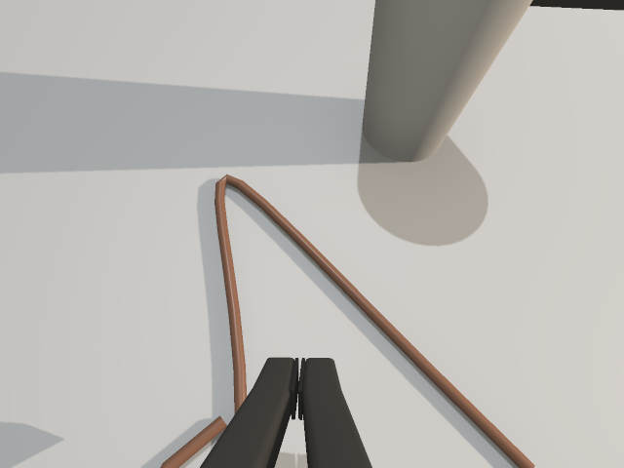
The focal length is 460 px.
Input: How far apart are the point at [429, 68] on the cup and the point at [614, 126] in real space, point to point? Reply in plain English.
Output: Straight line: 170 millimetres.
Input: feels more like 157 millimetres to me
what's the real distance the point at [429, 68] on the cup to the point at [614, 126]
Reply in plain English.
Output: Roughly 170 millimetres.
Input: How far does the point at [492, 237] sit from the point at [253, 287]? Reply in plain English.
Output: About 129 millimetres.
